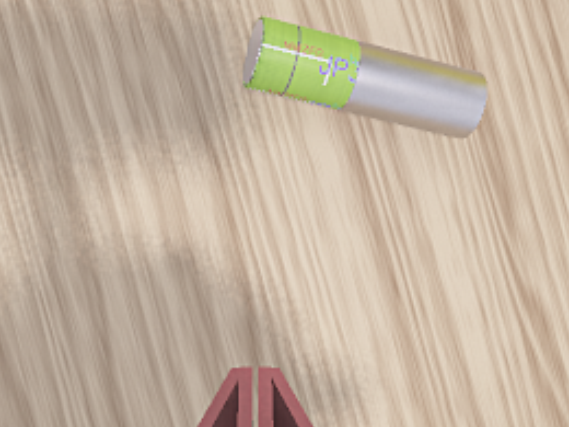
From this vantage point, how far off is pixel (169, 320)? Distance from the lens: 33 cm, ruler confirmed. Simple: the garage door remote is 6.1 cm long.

33 cm

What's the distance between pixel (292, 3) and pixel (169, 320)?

13.8 cm

